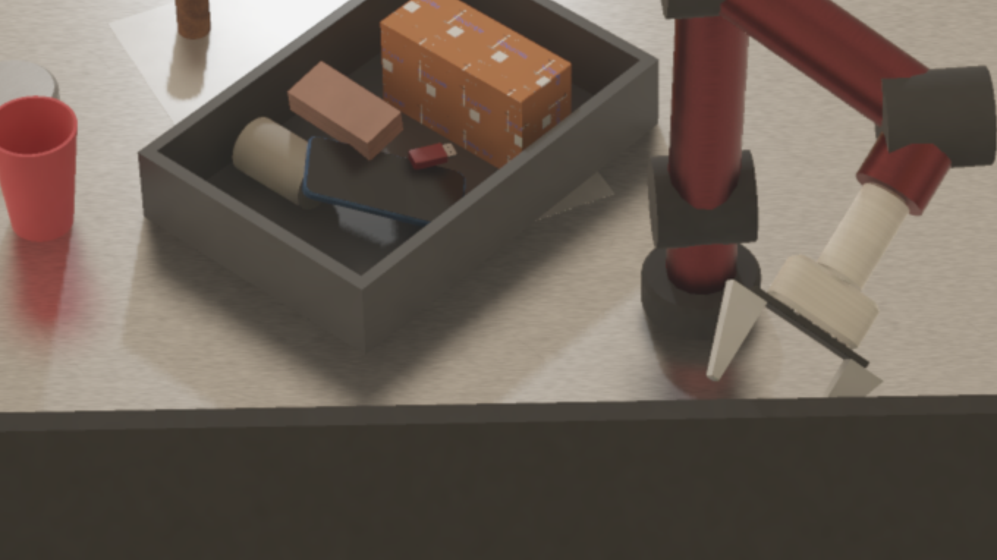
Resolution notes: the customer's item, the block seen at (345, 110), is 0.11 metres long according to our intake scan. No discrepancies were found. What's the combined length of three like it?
Going by the figure you gave, it's 0.33 metres.
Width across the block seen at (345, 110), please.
0.06 metres
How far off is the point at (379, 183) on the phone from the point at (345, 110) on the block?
It comes to 0.08 metres.
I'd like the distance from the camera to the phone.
The camera is 4.34 metres from the phone.
